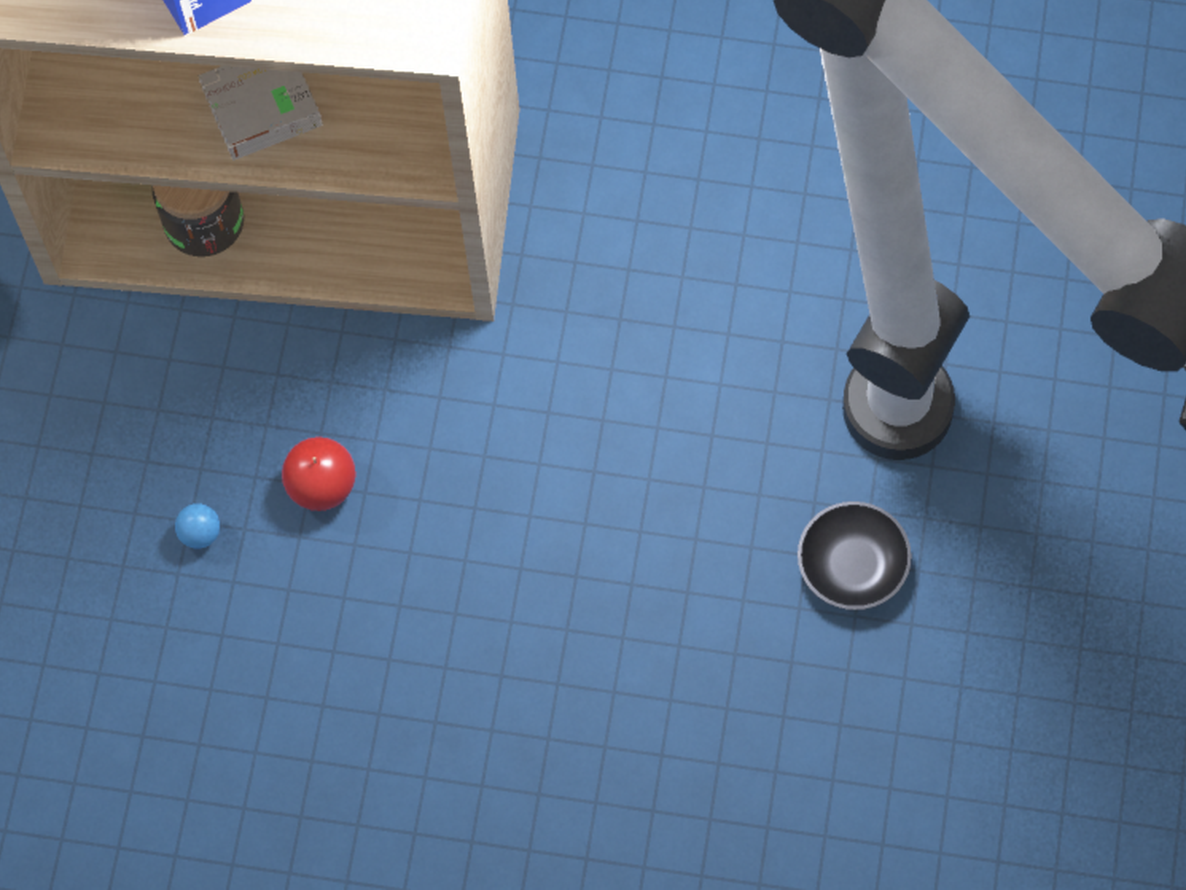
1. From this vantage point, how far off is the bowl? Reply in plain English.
Roughly 10.3 feet.
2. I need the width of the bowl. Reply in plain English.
Maybe 0.3 feet.
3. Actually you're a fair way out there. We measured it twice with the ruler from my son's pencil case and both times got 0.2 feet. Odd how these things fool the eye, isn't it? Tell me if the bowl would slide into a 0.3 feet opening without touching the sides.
Yes.
